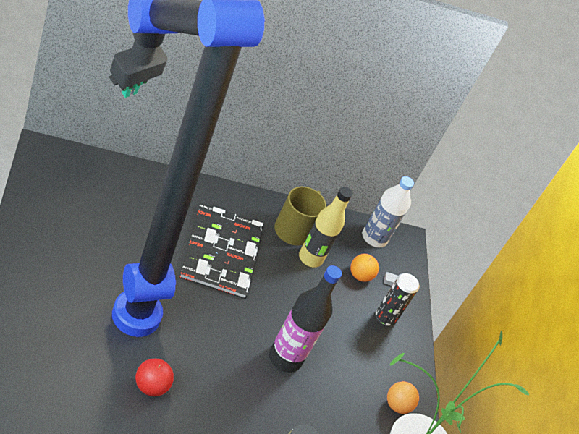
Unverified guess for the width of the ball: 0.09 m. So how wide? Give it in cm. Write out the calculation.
Distance from the camera ≈ 228.4 cm
Endpoints: (387, 397), (418, 397)
Span in pixels = 418 − 387 = 31 px
Focal length ≈ 1100 px
Actual span = distance from the camera × span in pixels / focal length = 228.4 × 31 / 1100 = 6.4 cm
